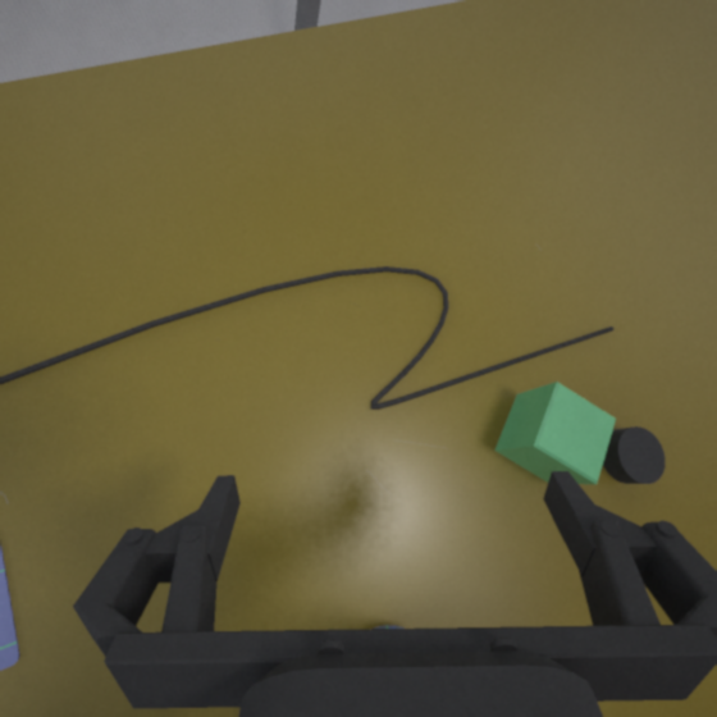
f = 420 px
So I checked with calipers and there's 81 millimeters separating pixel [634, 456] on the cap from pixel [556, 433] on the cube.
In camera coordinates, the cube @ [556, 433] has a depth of 228 millimeters.
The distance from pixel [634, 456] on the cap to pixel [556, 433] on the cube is 81 millimeters.
